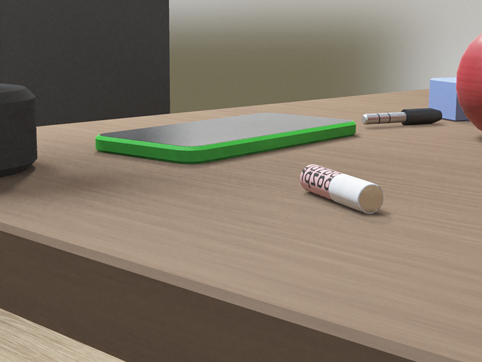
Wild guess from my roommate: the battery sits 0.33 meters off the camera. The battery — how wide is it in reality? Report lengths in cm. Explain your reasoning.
Depth ≈ 32.6 cm
Opposite edges: (337, 201), (346, 174)
Span in pixels = √((346 − 337)² + (201 − 174)²) = 28 px
Focal length ≈ 920 px
Physical span = depth × span in pixels ÷ focal length = 32.6 × 28 ÷ 920 = 1.0 cm
